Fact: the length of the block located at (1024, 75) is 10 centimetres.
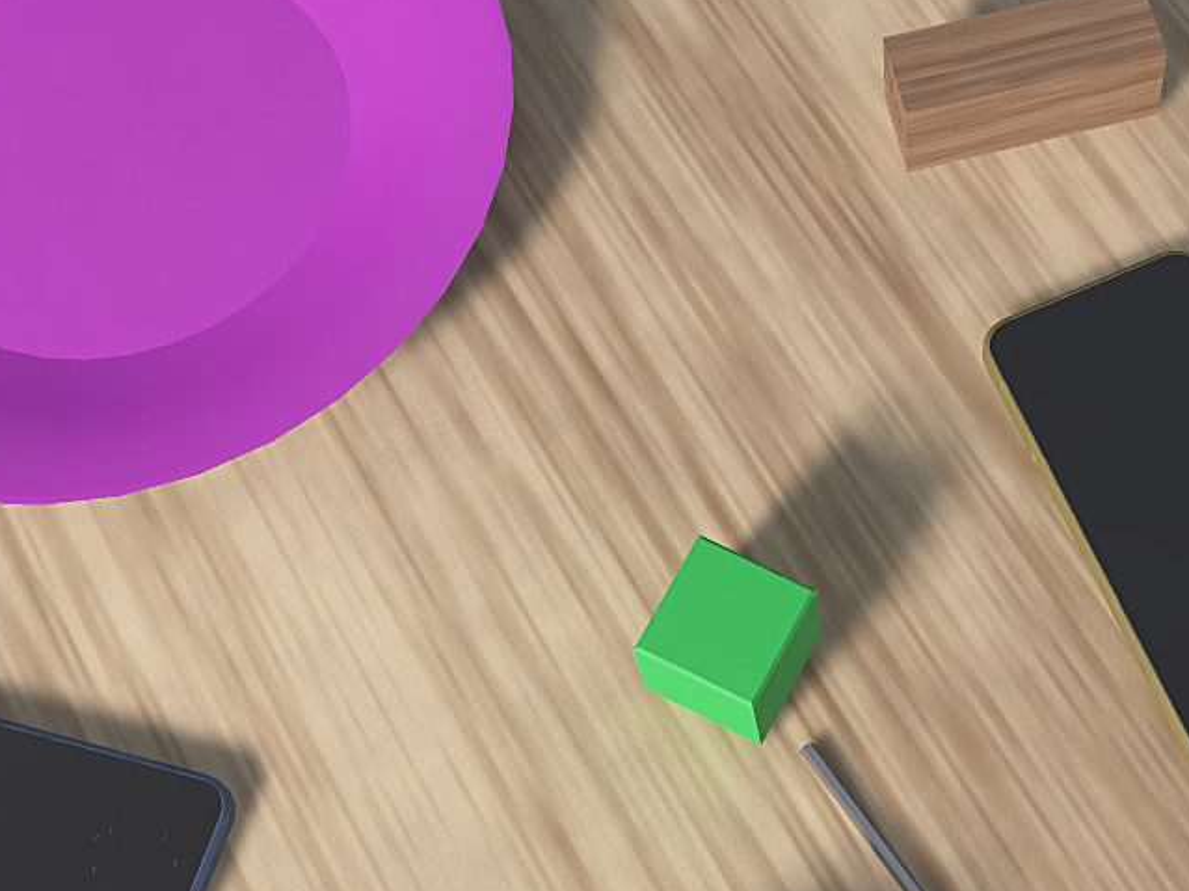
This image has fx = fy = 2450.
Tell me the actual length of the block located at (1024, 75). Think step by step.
True span ≈ 10.0 cm (given)
Answer: 10.0 cm
